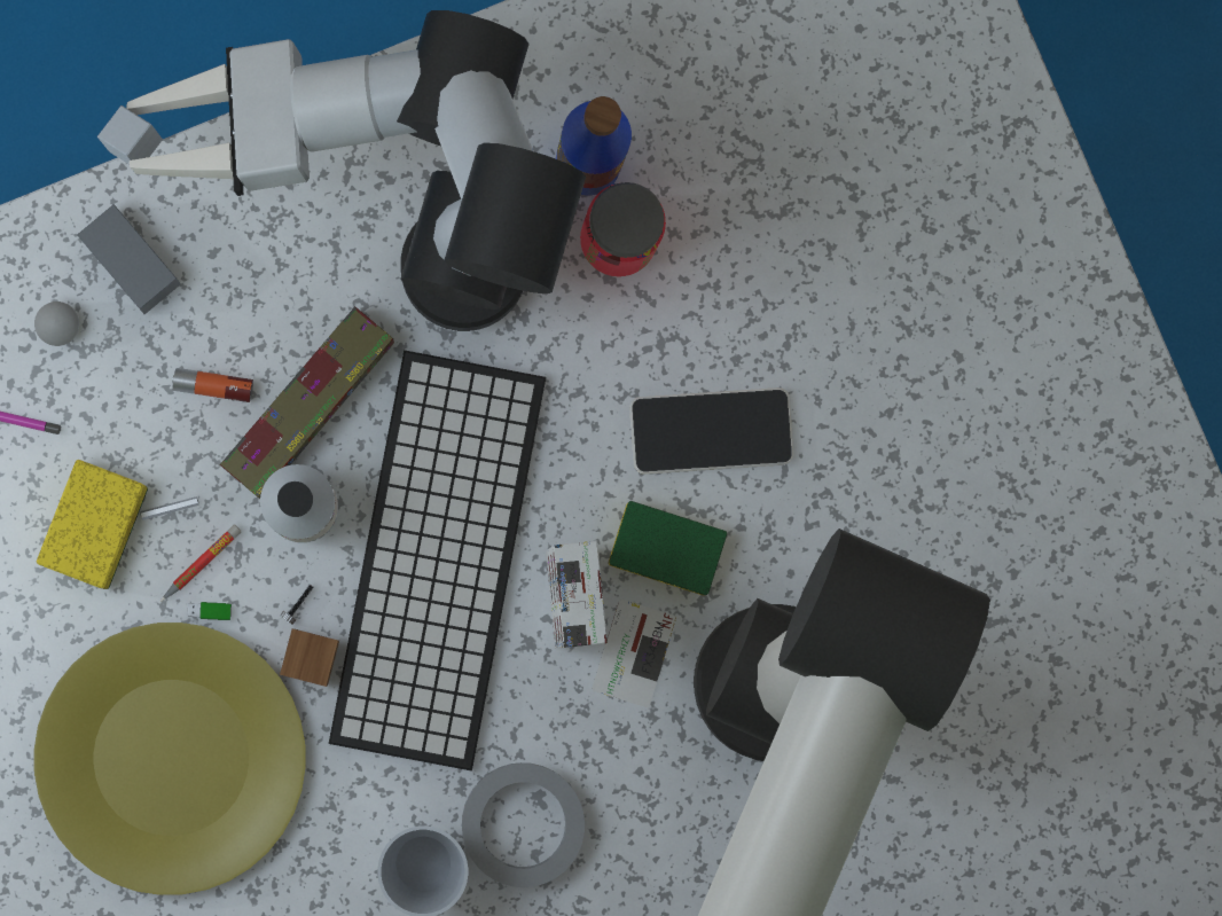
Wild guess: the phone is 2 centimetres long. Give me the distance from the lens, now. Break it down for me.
Actual size ≈ 14.3 cm
Opposite edges: (632, 436), (791, 425)
Apparent size = sqrt((791 - 632)^2 + (436 - 425)^2) = 159 px
Focal length ≈ 2830 px
Distance = focal length * actual size / apparent size = 2830 * 14.3 / 159 = 254.5 cm
